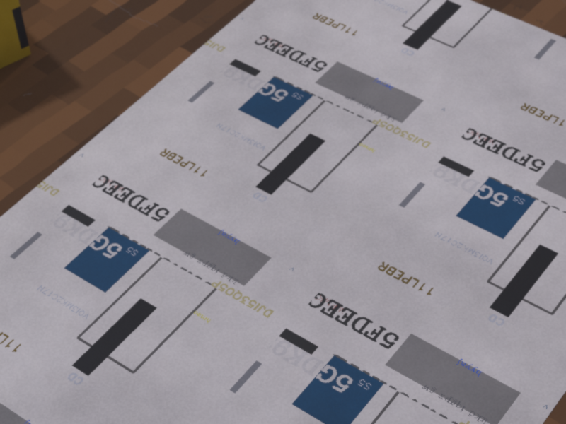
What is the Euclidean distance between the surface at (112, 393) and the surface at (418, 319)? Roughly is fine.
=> 11 cm
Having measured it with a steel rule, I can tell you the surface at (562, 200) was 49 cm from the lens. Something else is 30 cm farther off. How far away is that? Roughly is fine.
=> 79 cm
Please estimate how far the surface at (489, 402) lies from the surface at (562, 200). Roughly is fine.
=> 10 cm
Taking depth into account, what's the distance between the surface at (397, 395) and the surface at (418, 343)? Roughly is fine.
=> 2 cm
